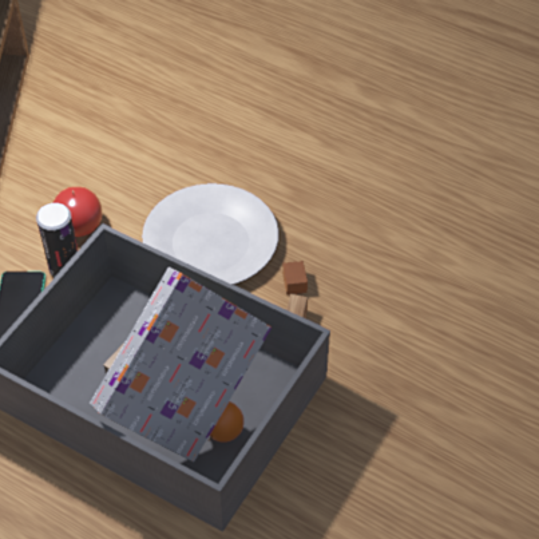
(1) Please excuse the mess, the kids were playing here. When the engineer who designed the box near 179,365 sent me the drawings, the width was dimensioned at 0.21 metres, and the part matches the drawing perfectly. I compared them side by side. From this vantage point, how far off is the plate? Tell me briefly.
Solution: 2.45 metres from the camera.
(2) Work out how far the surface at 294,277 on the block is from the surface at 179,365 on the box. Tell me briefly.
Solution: Straight line: 0.42 metres.
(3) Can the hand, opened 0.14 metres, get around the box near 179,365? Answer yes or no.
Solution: no
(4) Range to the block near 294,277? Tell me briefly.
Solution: 2.33 metres from the camera.
